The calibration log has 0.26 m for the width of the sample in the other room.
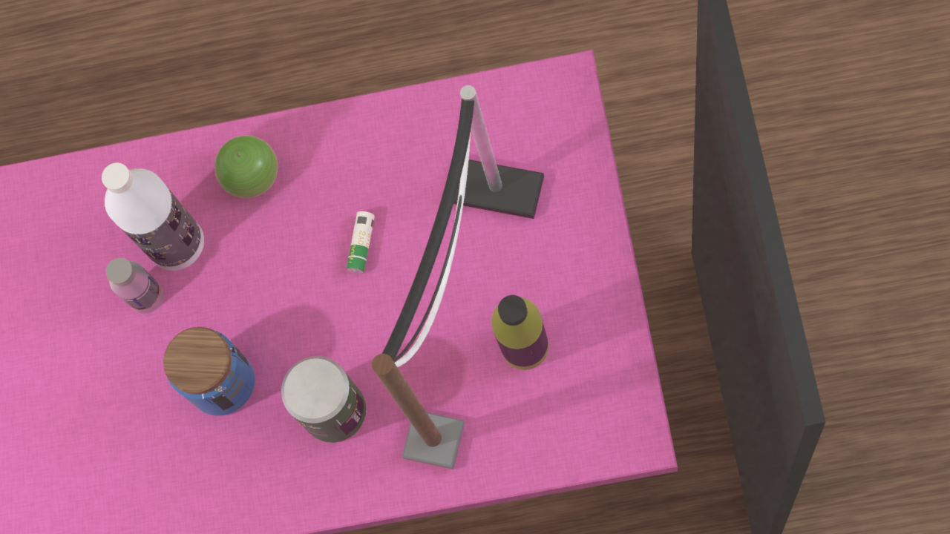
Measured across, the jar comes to 0.08 m.
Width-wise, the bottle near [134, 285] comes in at 0.04 m.
